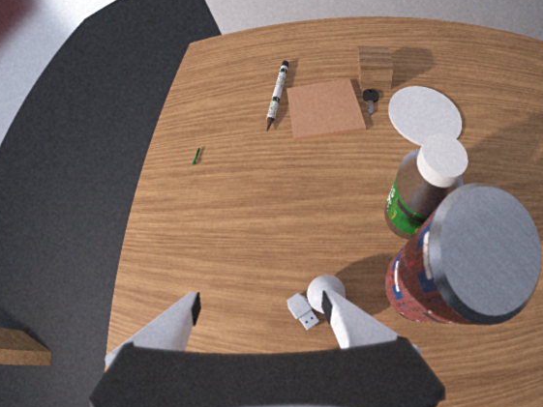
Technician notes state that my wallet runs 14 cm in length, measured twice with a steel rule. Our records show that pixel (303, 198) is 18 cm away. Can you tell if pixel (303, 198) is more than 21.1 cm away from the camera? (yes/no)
no
